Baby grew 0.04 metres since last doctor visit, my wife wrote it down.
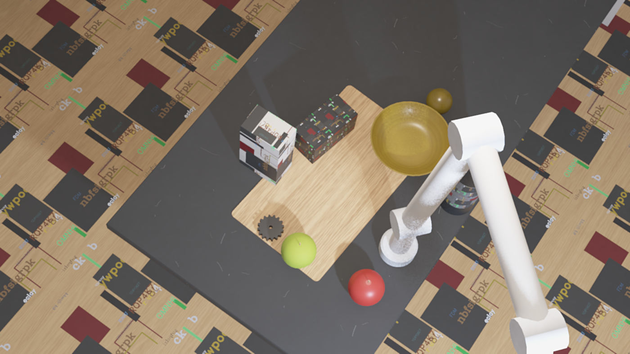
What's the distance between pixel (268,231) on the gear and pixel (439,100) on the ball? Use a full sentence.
Going straight from pixel (268,231) on the gear to pixel (439,100) on the ball covers 0.46 metres.
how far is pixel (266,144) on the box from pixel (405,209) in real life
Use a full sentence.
Taking depth into account, pixel (266,144) on the box and pixel (405,209) are 0.29 metres apart.
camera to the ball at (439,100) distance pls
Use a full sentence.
The ball at (439,100) sits 2.05 metres from the camera.
